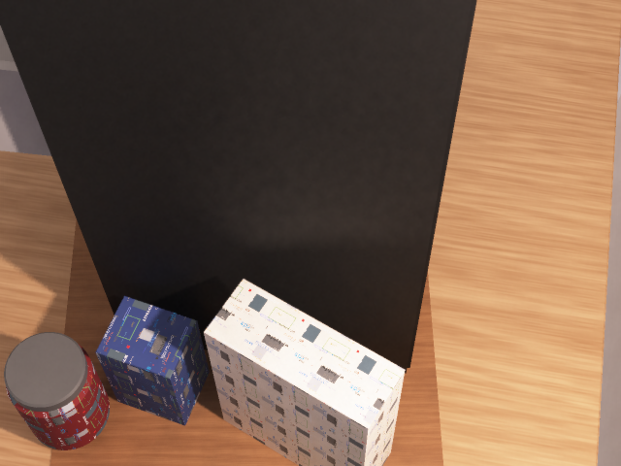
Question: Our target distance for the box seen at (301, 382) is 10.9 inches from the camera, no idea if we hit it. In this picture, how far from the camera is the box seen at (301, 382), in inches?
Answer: 34.1

